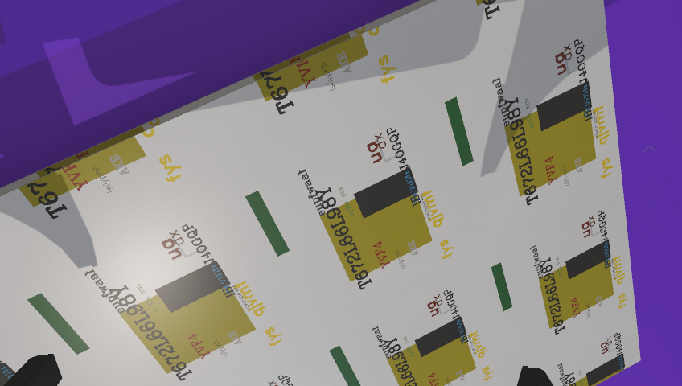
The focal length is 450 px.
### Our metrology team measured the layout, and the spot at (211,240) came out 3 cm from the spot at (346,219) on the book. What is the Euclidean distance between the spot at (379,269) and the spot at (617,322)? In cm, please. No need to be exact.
9 cm

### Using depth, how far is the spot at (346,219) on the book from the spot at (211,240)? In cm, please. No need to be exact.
3 cm

